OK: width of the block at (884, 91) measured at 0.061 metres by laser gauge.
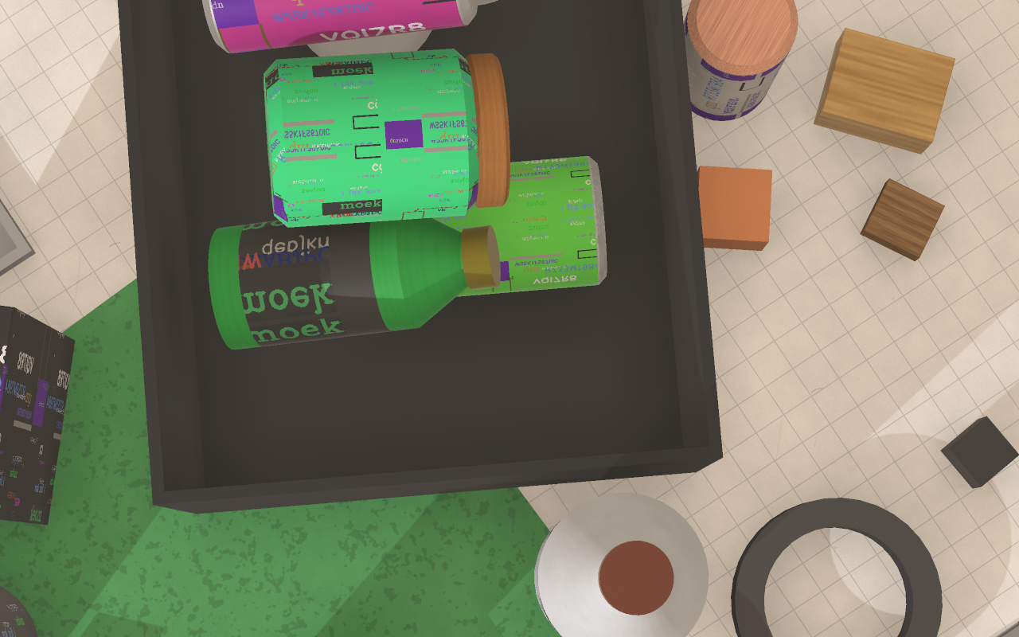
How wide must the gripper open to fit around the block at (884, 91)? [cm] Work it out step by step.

Physical span ≈ 6.1 cm (given)
So the width is 6.1 cm.
